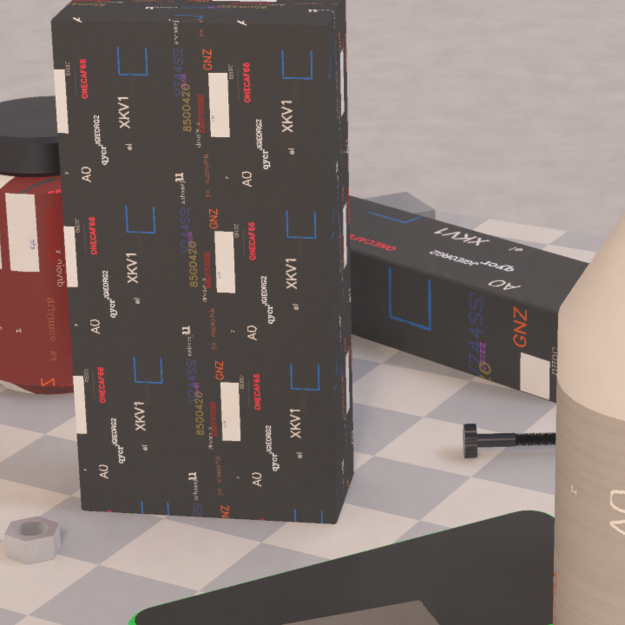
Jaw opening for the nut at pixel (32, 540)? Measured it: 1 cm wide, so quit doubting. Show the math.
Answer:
Real size ≈ 1.0 cm (as stated)
No estimate is needed, so the answer is 1.0 cm.
